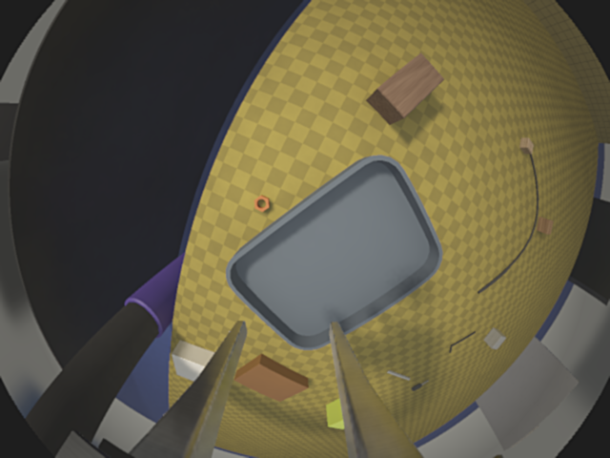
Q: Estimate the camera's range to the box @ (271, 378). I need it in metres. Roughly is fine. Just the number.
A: 0.29
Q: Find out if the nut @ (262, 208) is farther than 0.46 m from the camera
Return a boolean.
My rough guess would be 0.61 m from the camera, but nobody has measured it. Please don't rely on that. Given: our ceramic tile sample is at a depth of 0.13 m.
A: False.
